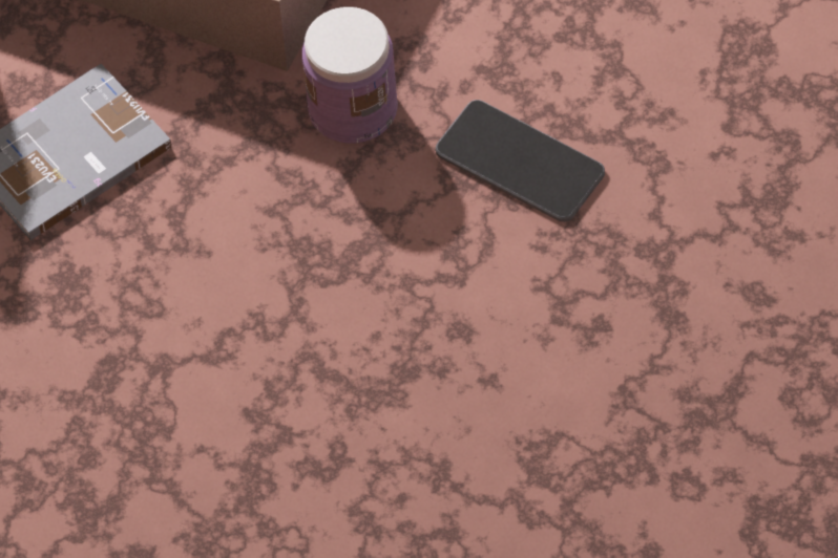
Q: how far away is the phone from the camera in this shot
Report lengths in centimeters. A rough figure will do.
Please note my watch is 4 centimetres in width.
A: It's about 473 centimetres away.
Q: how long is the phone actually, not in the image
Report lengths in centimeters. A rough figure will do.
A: It measures roughly 15 centimetres.
